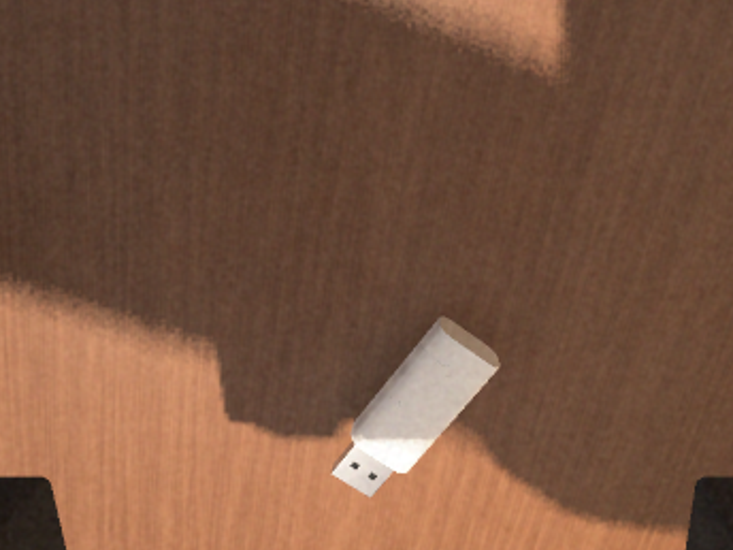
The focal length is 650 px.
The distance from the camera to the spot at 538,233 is 0.143 m.
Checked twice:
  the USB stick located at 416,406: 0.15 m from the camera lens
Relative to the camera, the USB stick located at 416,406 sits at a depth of 0.15 m.
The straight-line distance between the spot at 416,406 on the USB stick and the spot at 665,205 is 0.073 m.
